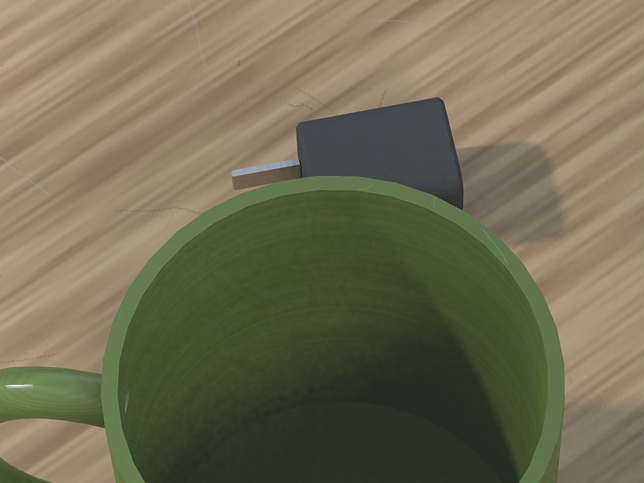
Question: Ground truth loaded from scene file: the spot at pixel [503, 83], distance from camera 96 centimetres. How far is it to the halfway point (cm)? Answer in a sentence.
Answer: It works out to 48 centimetres.

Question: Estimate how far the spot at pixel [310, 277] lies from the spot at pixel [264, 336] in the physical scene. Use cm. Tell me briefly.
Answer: Straight line: 3 centimetres.

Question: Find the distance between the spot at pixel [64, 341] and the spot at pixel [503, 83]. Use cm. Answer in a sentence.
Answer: It comes to 14.8 centimetres.

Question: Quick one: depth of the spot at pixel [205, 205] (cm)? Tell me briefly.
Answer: 94.4 centimetres from the camera.

